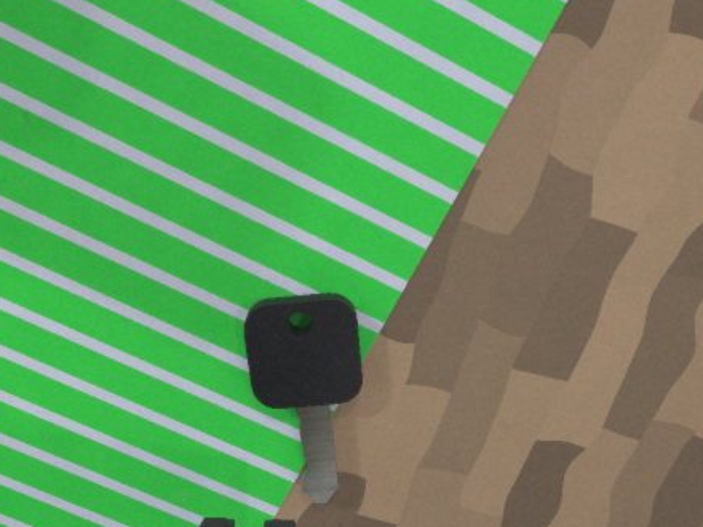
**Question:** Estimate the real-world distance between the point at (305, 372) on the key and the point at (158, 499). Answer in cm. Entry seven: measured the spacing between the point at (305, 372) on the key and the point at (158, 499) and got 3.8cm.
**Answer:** 3.8

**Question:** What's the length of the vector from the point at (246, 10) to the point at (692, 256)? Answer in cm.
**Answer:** 7.8

